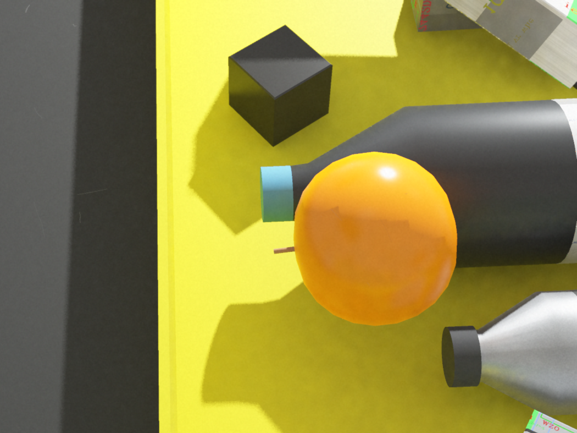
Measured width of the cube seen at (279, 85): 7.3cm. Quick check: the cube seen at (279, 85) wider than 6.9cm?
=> Yes.
